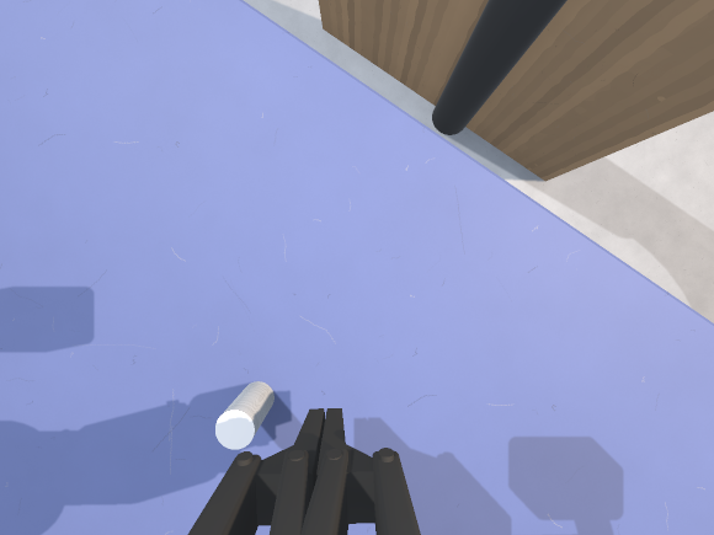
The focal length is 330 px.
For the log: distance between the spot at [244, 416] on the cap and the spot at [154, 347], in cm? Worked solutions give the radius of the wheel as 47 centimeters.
6.7 centimeters.
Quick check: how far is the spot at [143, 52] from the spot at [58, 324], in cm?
14.3 centimeters.
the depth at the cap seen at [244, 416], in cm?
13.4 centimeters.
